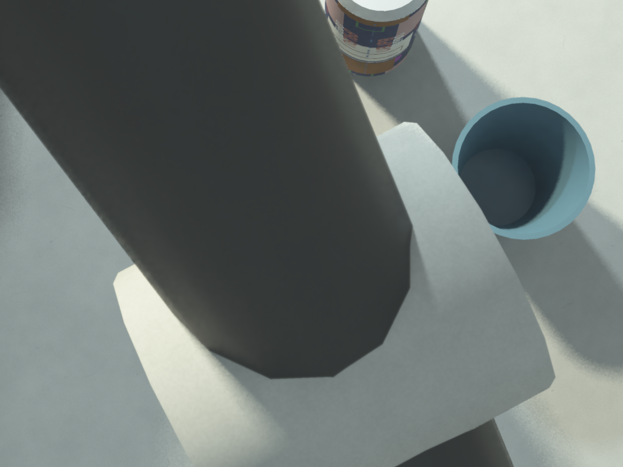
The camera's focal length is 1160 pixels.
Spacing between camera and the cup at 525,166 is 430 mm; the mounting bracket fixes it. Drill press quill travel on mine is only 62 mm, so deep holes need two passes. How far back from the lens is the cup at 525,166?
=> 430 mm.
